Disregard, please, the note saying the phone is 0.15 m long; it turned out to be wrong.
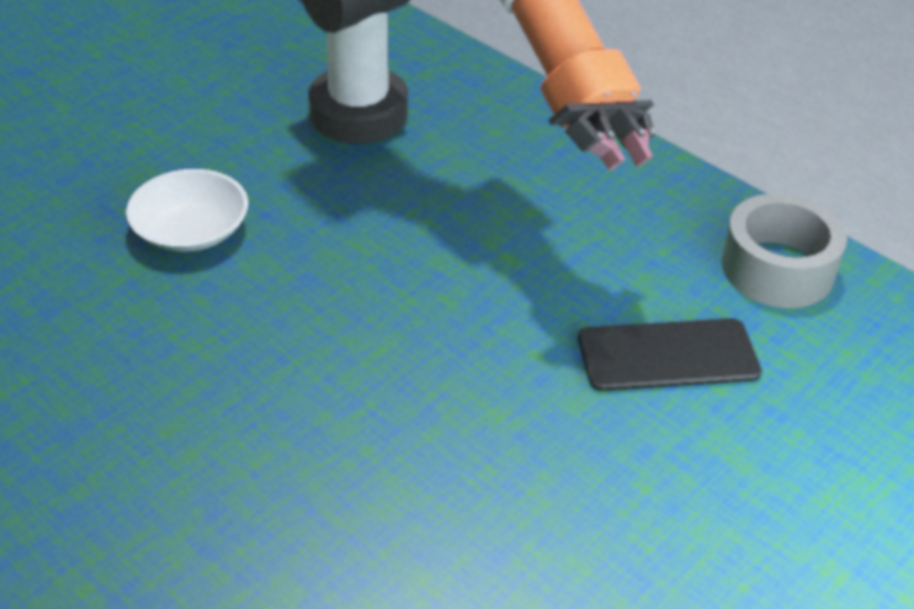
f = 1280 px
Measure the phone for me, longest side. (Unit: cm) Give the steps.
Distance from the camera ≈ 109.0 cm
Endpoints: (582, 359), (752, 348)
Apparent size = √((752 − 582)² + (359 − 348)²) = 170 px
Physical size = distance from the camera × apparent size / focal length = 109.0 × 170 / 1280 = 14.5 cm
